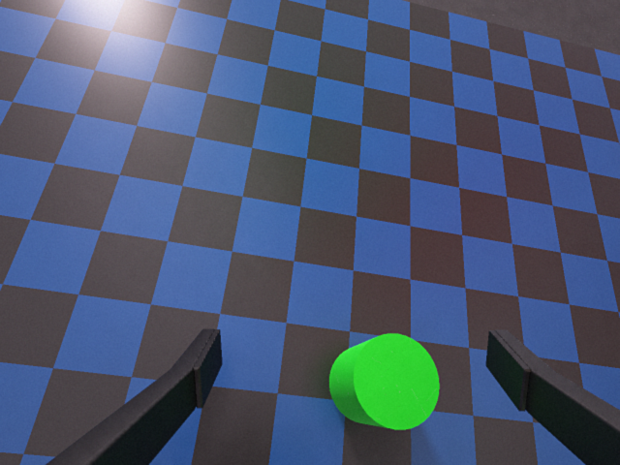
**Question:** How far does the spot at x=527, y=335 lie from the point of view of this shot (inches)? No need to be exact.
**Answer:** 7in.

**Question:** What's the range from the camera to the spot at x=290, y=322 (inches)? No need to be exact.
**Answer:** 6in.

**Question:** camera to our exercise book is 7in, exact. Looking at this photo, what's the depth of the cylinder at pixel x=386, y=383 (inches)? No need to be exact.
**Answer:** 5in.

